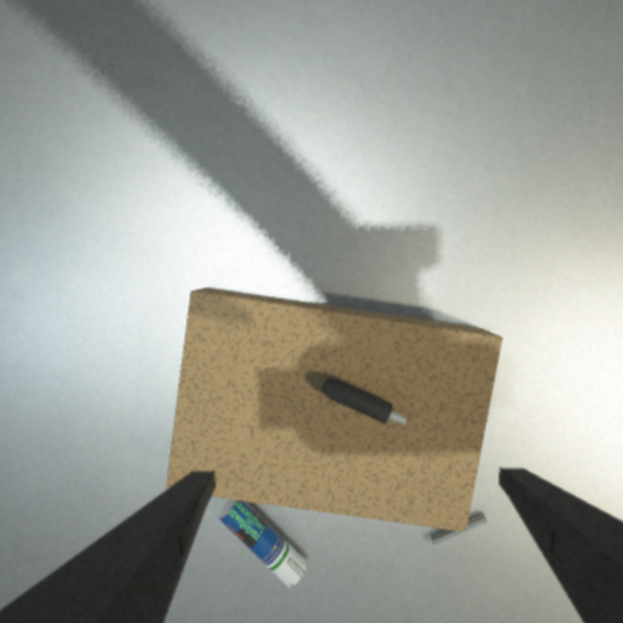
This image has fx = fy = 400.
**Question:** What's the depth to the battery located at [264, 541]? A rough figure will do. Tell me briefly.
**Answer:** The camera is separated from the battery located at [264, 541] by 10 inches.

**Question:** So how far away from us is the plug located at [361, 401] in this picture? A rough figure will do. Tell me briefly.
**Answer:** The plug located at [361, 401] is at a depth of 9 inches.

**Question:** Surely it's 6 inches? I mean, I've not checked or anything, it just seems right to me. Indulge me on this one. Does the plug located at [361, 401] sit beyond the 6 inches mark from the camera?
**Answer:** Yes

